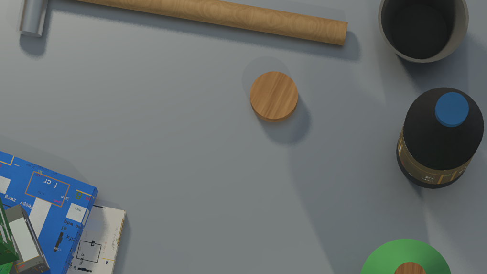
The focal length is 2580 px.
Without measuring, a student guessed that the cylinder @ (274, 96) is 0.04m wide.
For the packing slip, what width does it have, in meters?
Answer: I'd put it at 0.05m.
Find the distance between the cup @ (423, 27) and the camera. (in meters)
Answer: It's about 2.66m away.
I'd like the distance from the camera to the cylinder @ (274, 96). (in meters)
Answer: Looks like 2.63m.
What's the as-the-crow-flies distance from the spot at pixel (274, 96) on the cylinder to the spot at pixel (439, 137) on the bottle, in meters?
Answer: It's about 0.27m.
